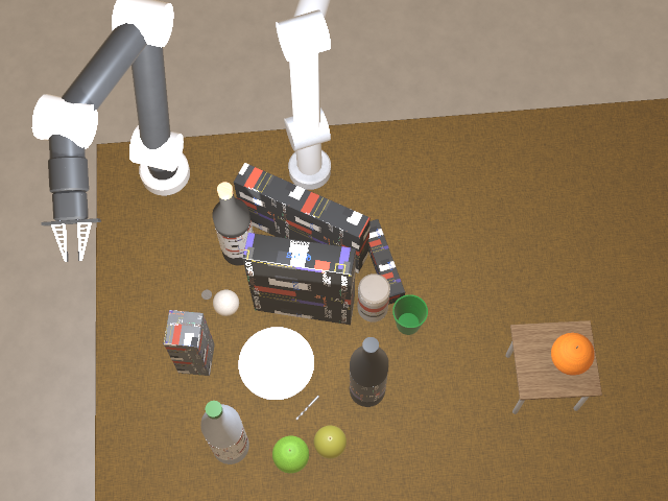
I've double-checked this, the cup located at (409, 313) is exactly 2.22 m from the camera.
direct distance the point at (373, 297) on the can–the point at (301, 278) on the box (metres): 0.18
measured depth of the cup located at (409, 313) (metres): 2.22
